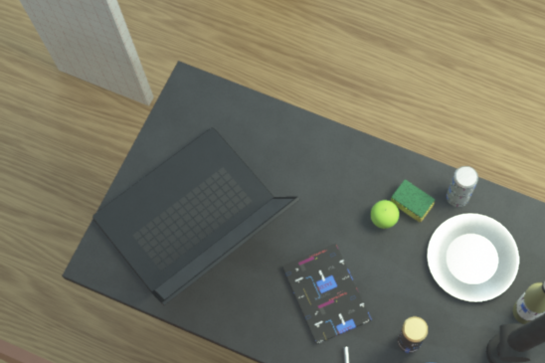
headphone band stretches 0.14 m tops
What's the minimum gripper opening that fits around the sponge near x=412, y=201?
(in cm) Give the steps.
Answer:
Depth ≈ 207.9 cm
Endpoints: (397, 190), (427, 211)
Size in pixels = √((427 - 397)² + (211 - 190)²) = 37 px
Focal length ≈ 900 px
Real size = depth × size in pixels / focal length = 207.9 × 37 / 900 = 8.5 cm
